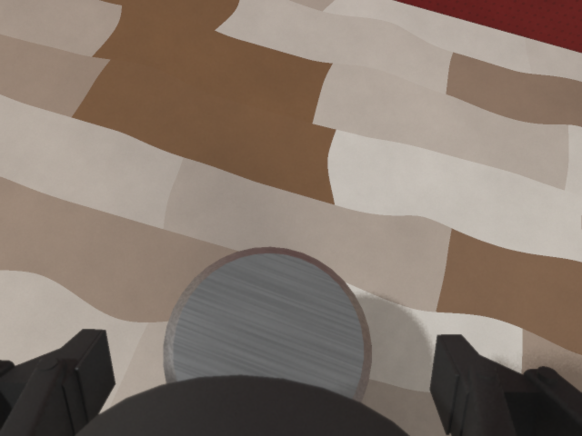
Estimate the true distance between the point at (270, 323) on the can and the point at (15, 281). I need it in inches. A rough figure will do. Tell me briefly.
Estimated: 7 in.
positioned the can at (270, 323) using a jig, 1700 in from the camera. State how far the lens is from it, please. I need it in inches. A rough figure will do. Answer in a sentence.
About 6 in, going by the photo. Is 1700 in a typo?
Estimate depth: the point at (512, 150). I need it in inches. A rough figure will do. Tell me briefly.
About 13 in from the camera.
